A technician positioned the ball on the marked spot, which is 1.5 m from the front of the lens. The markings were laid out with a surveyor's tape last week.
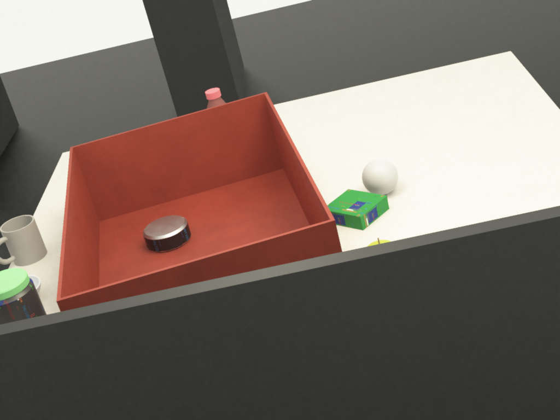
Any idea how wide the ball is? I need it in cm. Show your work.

Distance = 150.0 cm (your figure)
Opposite edges: (362, 176), (398, 176)
Size in the image = 398 − 362 = 36 px
Focal length ≈ 920 px
True size = distance × size in the image ÷ focal length = 150.0 × 36 ÷ 920 = 5.9 cm
